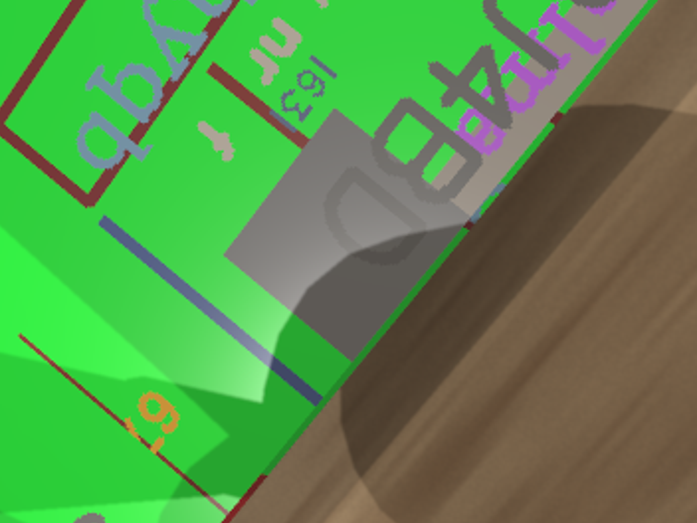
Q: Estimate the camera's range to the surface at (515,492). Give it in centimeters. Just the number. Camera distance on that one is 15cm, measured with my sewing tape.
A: 15
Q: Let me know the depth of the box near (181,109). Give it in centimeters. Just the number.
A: 12.7
